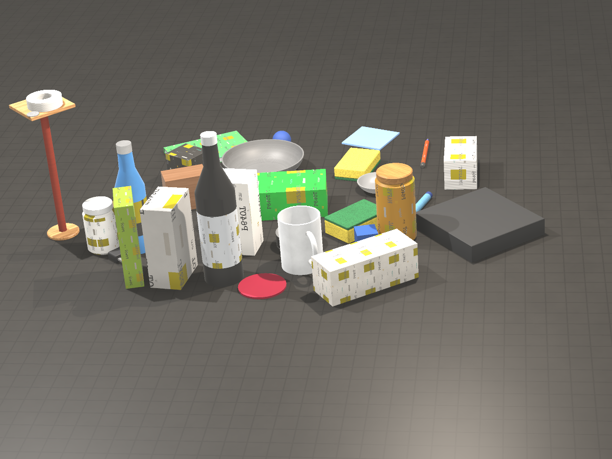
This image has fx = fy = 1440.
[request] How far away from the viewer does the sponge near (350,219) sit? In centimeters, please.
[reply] 287 centimeters
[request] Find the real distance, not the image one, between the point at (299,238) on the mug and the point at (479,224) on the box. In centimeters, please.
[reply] 37 centimeters
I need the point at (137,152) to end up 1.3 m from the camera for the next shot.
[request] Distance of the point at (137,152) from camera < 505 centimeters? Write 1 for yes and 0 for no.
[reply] 1
